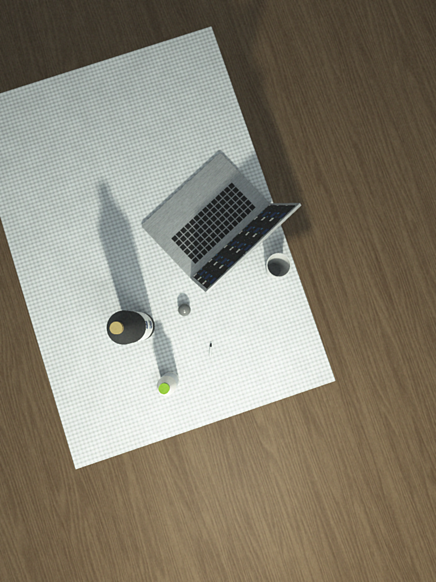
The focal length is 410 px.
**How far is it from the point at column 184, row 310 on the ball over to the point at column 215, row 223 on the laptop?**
292 millimetres

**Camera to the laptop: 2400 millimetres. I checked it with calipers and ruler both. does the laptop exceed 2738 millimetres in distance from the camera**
No

